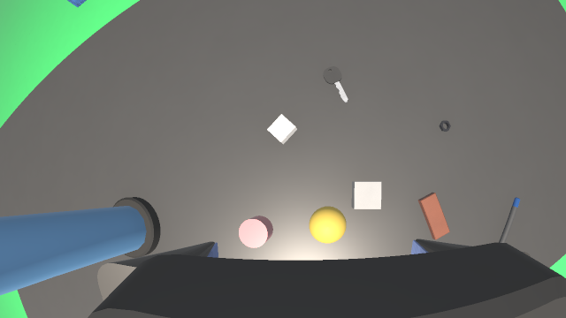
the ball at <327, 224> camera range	287 mm
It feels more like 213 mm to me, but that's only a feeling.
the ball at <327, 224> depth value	287 mm
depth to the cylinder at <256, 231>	308 mm
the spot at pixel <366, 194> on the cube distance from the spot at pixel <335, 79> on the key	149 mm
